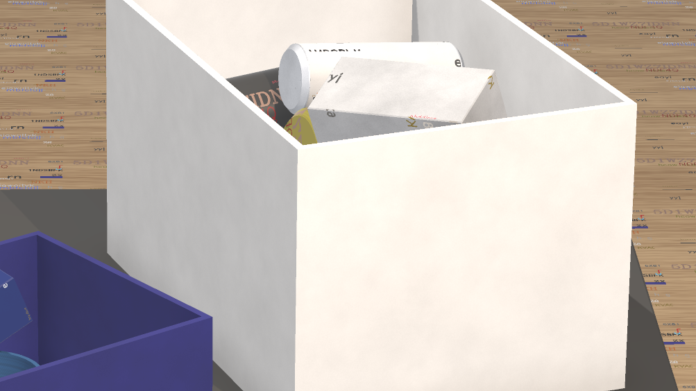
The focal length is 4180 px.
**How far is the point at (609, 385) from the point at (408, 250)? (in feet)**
0.7 ft.

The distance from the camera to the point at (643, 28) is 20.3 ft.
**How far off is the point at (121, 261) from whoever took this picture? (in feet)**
11.5 ft.

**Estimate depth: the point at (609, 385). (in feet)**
10.8 ft.

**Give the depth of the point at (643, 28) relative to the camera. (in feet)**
20.3 ft.

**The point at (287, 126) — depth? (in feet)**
11 ft.

